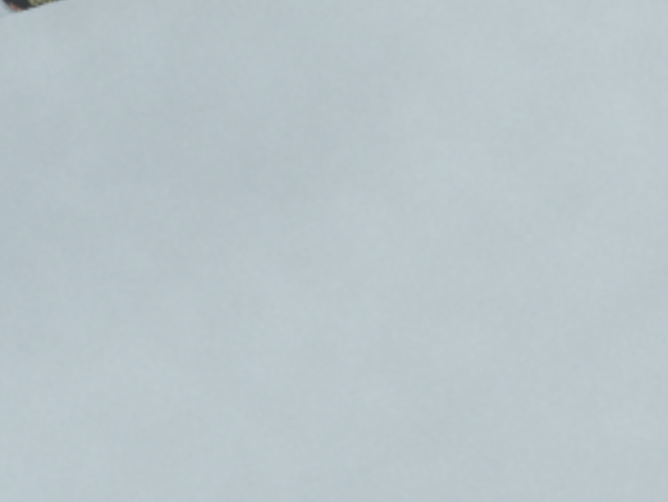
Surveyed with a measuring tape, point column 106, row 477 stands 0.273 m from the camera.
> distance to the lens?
0.273 m
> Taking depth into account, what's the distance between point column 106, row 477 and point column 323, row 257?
0.111 m
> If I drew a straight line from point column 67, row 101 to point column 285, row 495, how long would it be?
0.144 m
